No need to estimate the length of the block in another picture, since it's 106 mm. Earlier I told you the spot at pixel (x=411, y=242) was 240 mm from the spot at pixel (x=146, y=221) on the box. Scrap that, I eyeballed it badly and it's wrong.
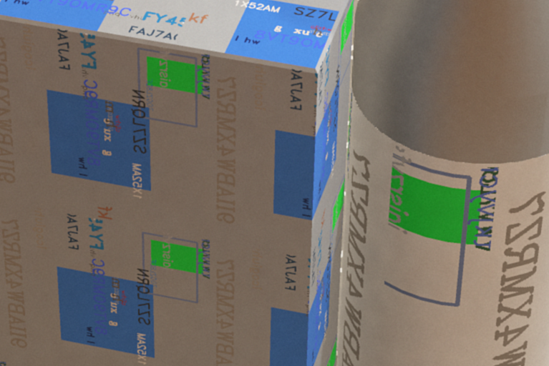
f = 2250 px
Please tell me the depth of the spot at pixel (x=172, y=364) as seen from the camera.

575 mm.

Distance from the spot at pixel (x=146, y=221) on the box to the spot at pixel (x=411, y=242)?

79 mm.

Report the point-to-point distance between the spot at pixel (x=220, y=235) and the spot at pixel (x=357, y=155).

64 mm.

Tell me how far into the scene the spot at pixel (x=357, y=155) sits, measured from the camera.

593 mm.

